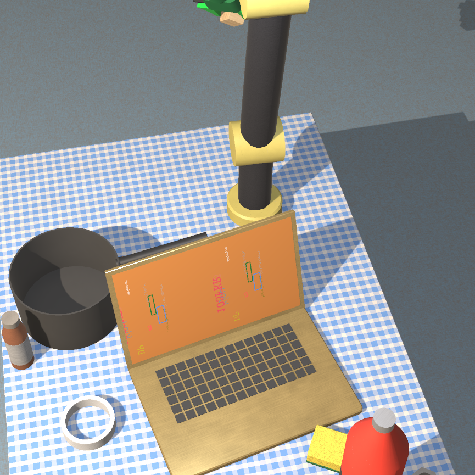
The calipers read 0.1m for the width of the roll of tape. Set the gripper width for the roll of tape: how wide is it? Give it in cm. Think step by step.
Real span ≈ 10.0 cm (from the question)
There's nothing to calculate: the width is 10.0 cm.
